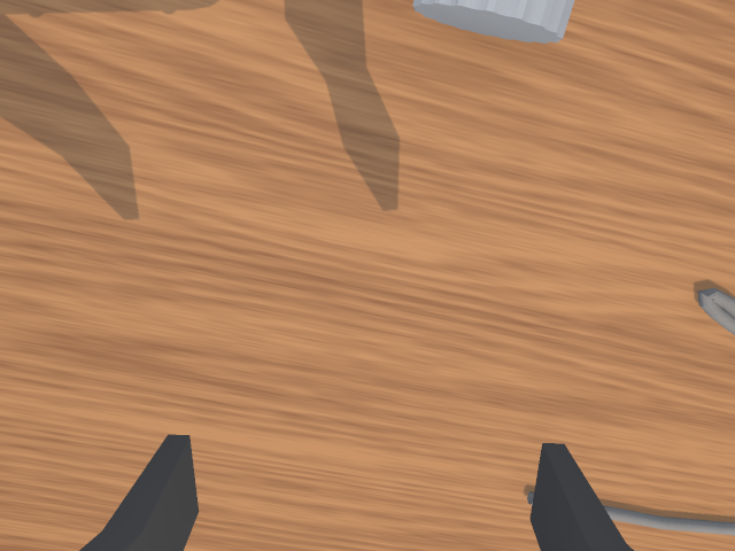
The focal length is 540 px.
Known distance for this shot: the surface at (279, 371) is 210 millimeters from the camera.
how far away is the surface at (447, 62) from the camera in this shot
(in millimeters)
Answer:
175 millimeters
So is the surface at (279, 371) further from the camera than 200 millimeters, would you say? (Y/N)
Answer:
Y
